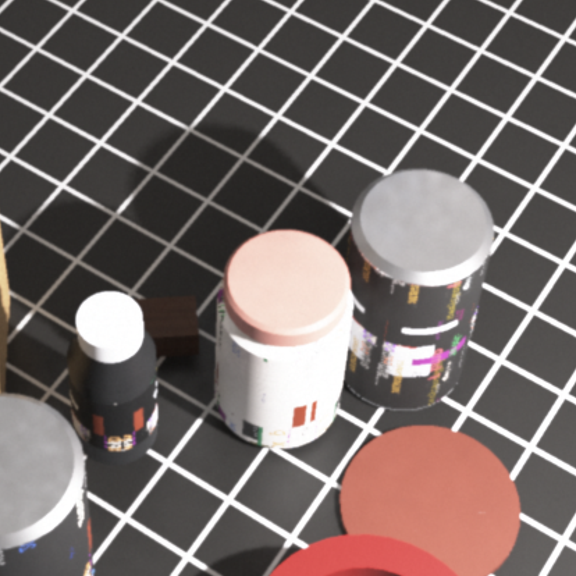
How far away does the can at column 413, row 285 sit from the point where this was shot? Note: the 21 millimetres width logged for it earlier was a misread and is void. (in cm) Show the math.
Physical span ≈ 6.1 cm
Opposite edges: (349, 280), (478, 299)
Apparent span = √((478 - 349)² + (299 - 280)²) = 130 px
Focal length ≈ 1790 px
Depth = focal length · physical span / apparent span = 1790 · 6.1 / 130 = 84.0 cm
